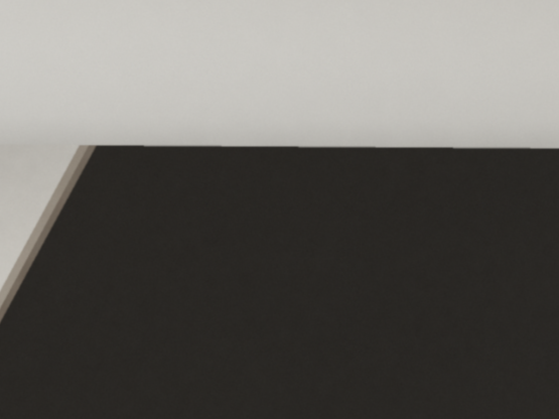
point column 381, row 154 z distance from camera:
171.1 cm
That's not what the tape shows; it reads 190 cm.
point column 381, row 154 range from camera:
190 cm
